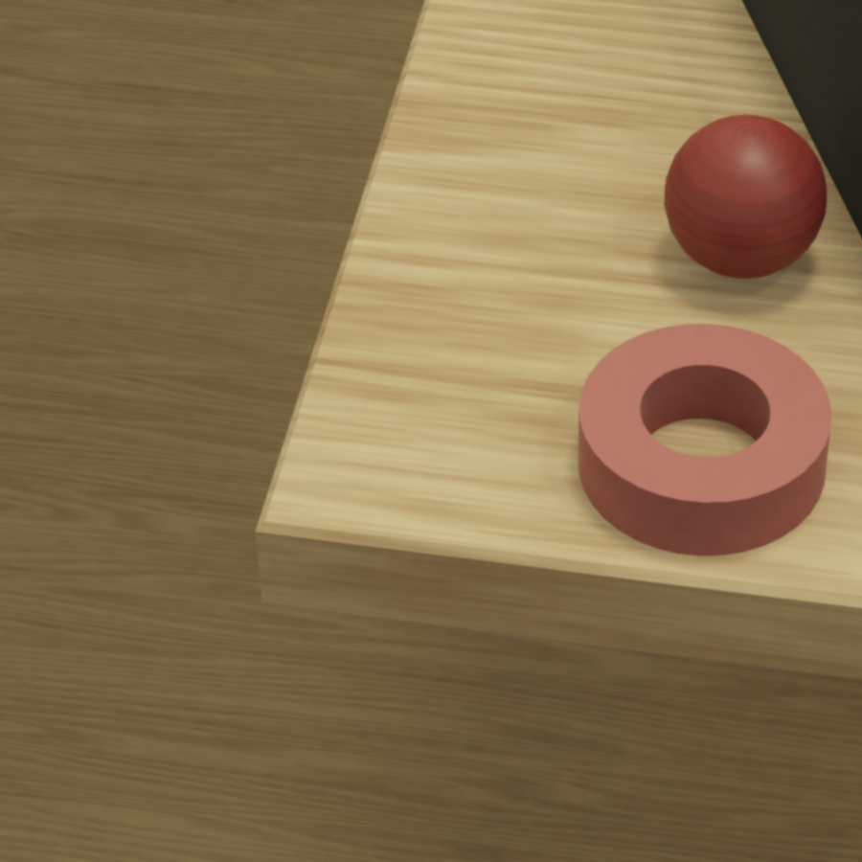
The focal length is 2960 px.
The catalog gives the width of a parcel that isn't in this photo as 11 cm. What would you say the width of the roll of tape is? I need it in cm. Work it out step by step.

Distance ≈ 71.6 cm
Opposite edges: (578, 427), (828, 452)
Span in pixels = sqrt((828 - 578)^2 + (452 - 427)^2) = 251 px
True span = distance * span in pixels / focal length = 71.6 * 251 / 2960 = 6.1 cm
